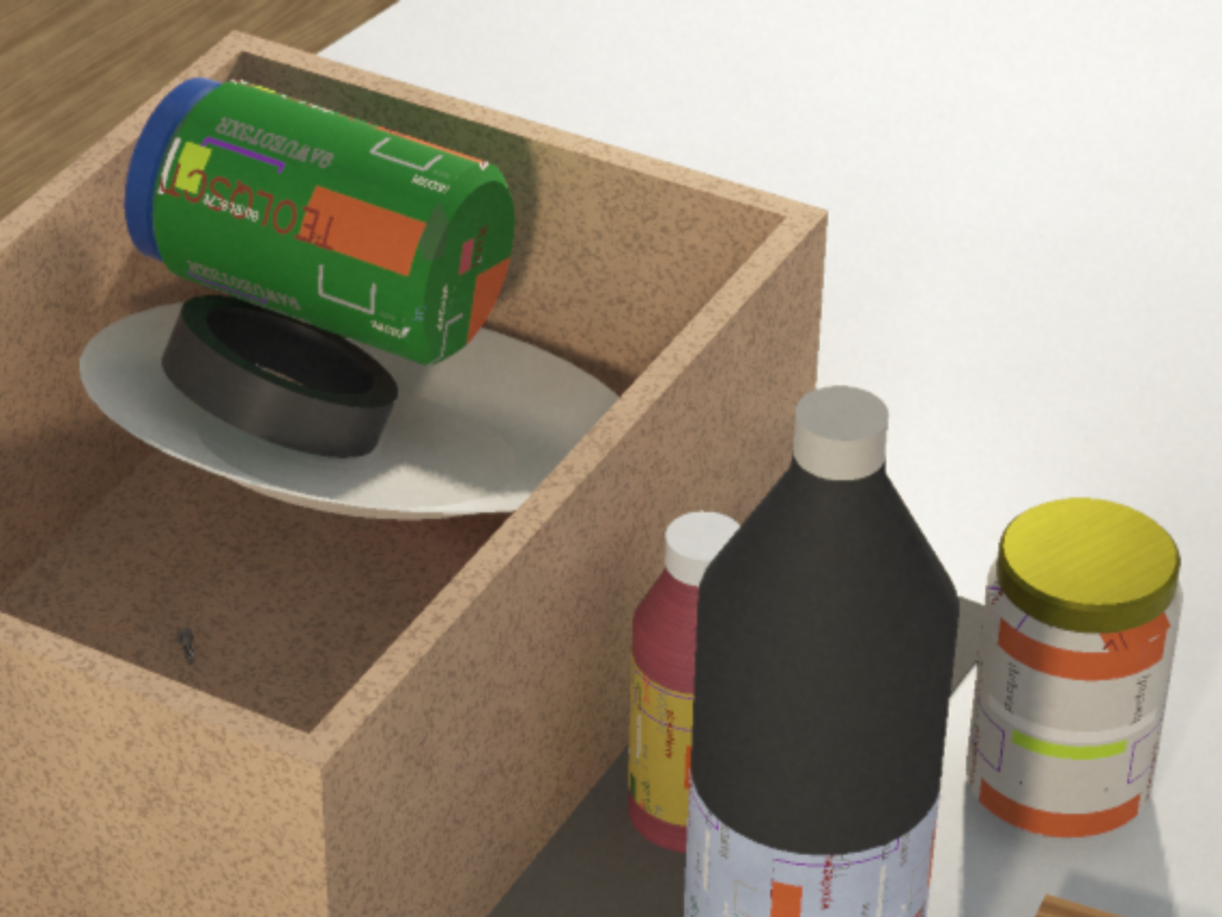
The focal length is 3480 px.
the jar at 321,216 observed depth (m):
1.44
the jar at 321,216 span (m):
0.17
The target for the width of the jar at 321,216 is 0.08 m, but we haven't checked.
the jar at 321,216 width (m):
0.09
